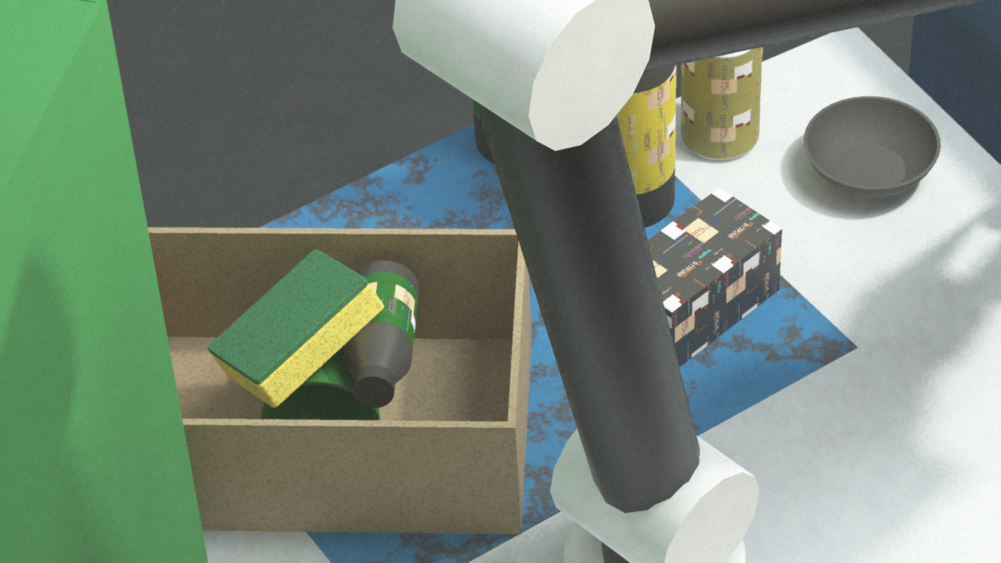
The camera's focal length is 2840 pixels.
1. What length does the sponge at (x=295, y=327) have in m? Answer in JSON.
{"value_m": 0.12}
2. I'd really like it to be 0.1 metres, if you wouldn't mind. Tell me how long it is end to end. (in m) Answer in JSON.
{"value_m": 0.12}
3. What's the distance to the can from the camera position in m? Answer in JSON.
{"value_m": 2.33}
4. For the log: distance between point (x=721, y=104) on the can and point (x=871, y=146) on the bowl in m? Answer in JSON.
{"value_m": 0.14}
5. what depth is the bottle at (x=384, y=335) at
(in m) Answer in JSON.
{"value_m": 2.09}
